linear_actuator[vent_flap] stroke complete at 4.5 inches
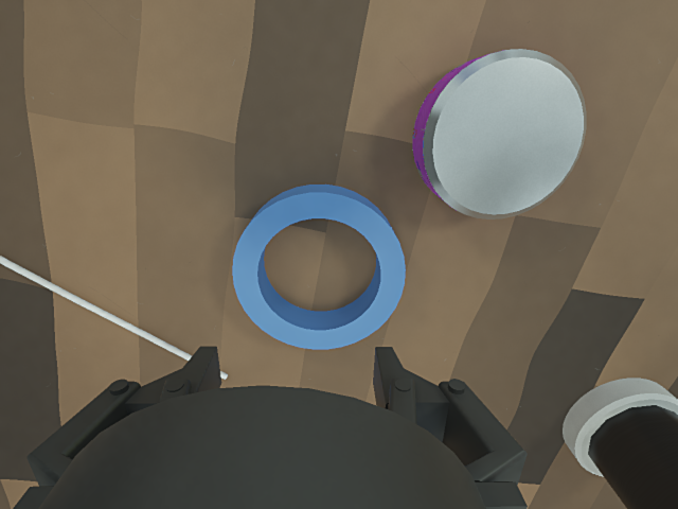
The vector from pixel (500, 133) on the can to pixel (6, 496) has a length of 19.1 inches.
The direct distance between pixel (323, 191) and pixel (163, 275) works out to 5 inches.
